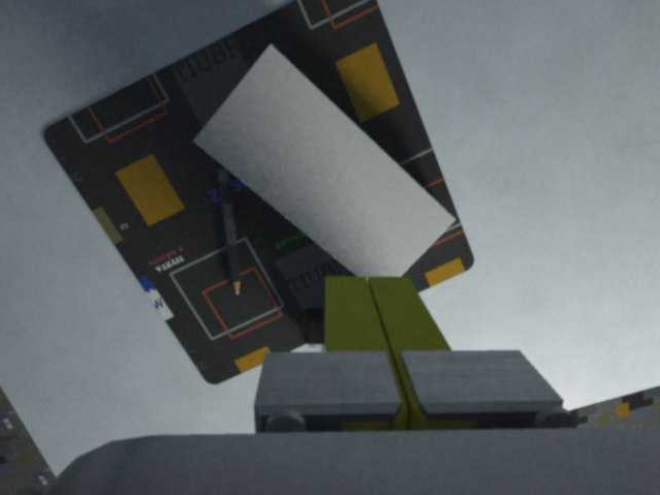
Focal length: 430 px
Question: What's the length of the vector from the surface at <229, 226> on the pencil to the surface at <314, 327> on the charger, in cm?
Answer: about 13.9 cm

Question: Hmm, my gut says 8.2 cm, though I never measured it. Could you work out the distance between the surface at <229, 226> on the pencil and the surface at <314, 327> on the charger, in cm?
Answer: about 13.9 cm

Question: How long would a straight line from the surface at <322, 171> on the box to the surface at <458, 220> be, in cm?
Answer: about 17.1 cm

